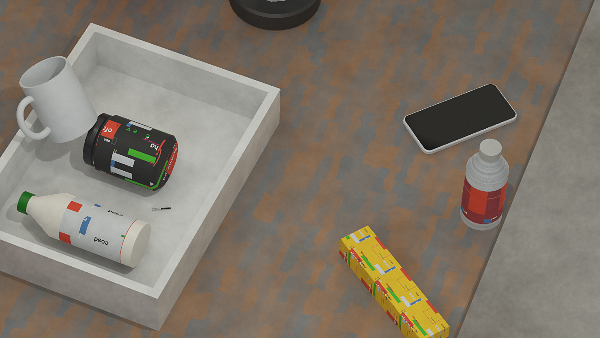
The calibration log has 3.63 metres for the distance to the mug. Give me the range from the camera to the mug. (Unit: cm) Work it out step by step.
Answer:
Depth ~ 363.0 cm (as stated)
There's nothing to calculate: the depth is 363.0 cm.
